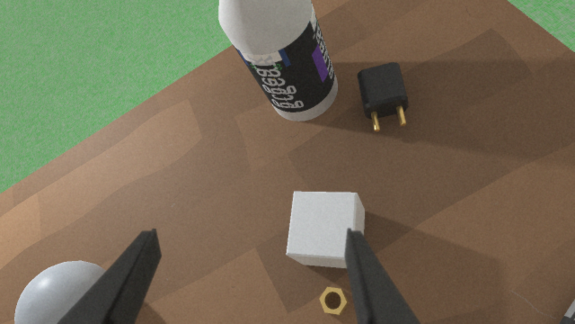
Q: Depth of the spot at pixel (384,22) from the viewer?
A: 33.2 centimeters
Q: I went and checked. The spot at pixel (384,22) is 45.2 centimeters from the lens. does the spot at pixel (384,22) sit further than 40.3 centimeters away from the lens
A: yep
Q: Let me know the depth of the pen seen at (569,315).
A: 27.9 centimeters
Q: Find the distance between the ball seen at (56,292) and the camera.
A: 34.1 centimeters
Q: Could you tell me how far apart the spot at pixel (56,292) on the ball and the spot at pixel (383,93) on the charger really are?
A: 36.1 centimeters
